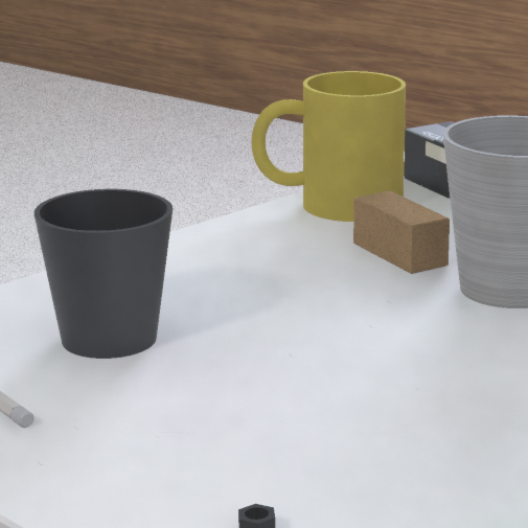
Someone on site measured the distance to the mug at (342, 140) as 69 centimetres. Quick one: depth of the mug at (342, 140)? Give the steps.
Distance from the camera = 69.0 cm (from the question)
There's nothing to calculate: the depth is 69.0 cm.
